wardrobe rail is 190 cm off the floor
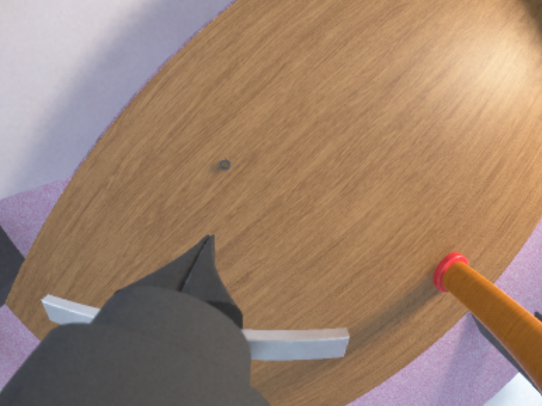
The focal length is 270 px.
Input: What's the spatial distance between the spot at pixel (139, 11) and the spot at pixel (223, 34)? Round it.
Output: 49 cm.
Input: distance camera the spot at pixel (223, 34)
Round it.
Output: 36 cm.
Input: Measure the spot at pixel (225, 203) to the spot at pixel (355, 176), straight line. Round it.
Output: 21 cm.
